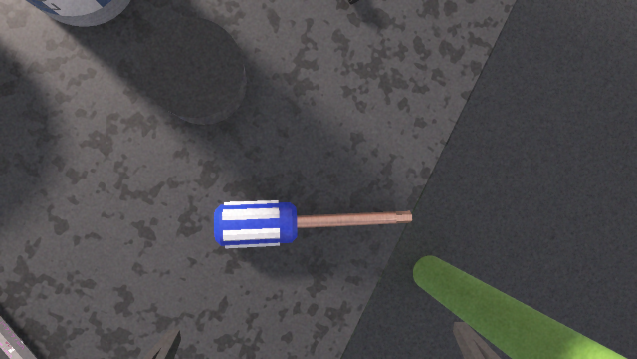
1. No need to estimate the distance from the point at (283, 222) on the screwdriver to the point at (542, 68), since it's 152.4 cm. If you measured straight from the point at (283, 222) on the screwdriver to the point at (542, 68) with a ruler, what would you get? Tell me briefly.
152.4 cm, going by the figure you gave.
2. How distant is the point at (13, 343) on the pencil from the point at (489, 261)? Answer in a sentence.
It comes to 146.5 cm.
